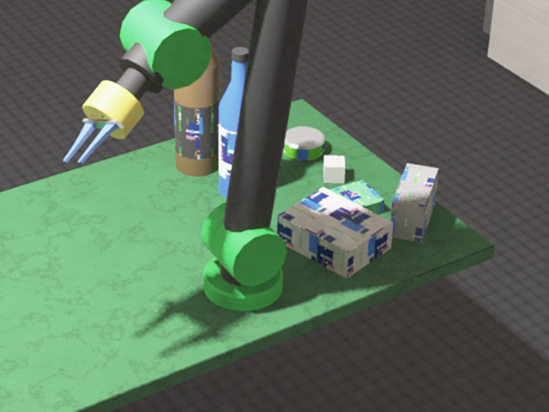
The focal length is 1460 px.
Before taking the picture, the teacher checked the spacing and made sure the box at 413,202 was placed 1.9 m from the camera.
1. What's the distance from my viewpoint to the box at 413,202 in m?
The depth is 1.9 m.
